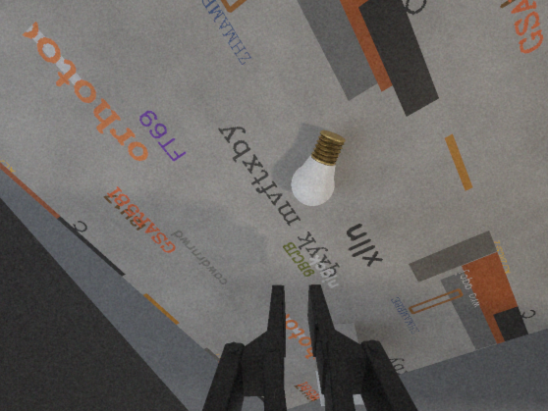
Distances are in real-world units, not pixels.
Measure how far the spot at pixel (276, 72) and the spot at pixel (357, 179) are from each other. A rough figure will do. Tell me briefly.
roughly 3 in
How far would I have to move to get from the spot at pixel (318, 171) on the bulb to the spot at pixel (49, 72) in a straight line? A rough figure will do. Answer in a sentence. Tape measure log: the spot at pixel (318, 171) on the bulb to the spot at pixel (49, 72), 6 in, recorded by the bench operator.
No need to estimate: it's 6 in.
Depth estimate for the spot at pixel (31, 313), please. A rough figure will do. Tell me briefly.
66 in.
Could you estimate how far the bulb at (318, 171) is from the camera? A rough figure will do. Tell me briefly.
6 in from the camera.
